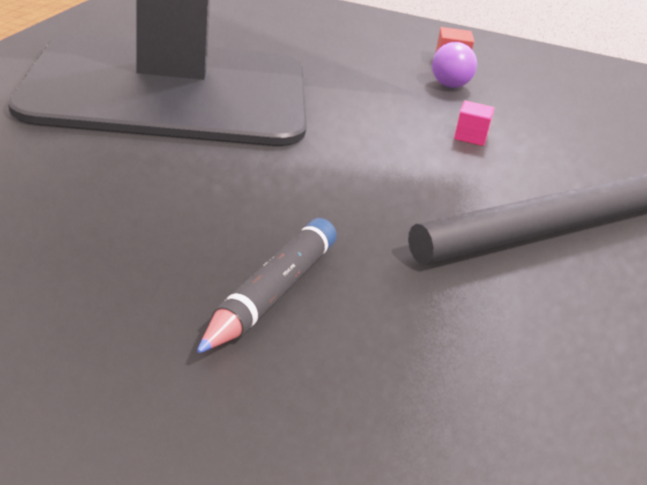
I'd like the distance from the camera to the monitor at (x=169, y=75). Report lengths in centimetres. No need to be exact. 65 centimetres
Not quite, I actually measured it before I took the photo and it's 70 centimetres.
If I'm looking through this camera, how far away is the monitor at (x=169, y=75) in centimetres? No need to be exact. 70 centimetres
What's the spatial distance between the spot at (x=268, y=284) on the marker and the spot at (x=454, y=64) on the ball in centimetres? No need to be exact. 40 centimetres
